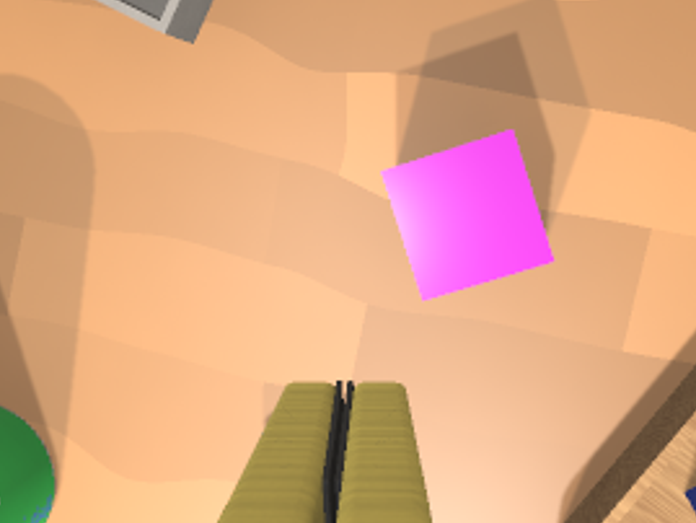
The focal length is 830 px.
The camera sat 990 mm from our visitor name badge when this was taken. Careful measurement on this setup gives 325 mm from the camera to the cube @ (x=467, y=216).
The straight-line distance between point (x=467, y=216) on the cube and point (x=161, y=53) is 170 mm.
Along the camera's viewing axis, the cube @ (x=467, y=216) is 325 mm out.
